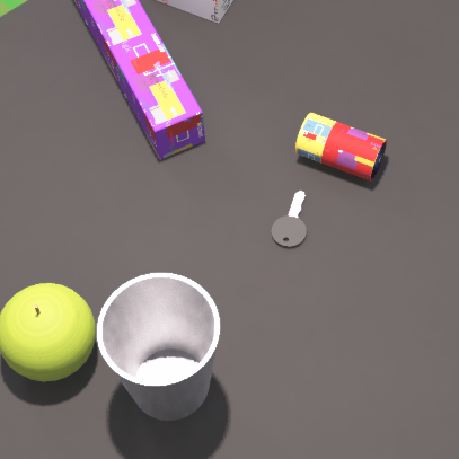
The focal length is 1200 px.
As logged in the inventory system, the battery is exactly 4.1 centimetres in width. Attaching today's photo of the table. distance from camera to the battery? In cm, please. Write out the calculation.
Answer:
Actual size = 4.1 cm (from the question)
Edge pixels: (333, 166), (347, 126)
Size in the image = √((347 - 333)² + (166 - 126)²) = 42 px
Distance from the camera = focal length · actual size / size in the image = 1200 · 4.1 / 42 = 117.1 cm
